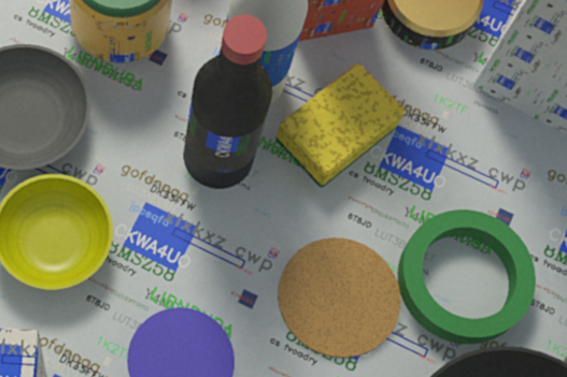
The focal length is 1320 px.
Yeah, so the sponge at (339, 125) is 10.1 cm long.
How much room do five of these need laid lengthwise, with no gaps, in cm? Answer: That would be 50.5 cm.
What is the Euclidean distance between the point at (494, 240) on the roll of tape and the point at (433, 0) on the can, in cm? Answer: 22.6 cm
